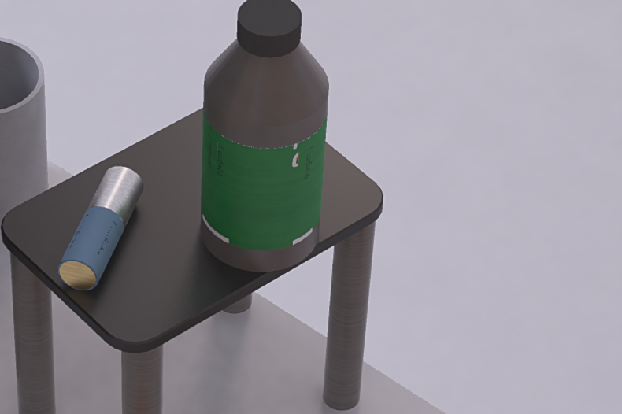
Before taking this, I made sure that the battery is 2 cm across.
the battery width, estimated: 2 cm
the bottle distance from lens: 119 cm
